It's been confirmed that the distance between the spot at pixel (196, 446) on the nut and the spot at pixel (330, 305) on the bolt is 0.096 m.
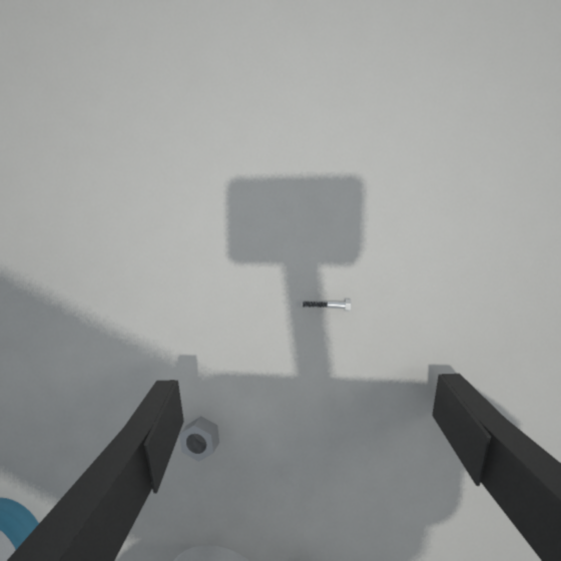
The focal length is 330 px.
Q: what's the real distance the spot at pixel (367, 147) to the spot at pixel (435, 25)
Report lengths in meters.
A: 0.049 m
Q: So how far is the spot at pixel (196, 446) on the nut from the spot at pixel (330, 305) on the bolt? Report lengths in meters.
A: 0.096 m
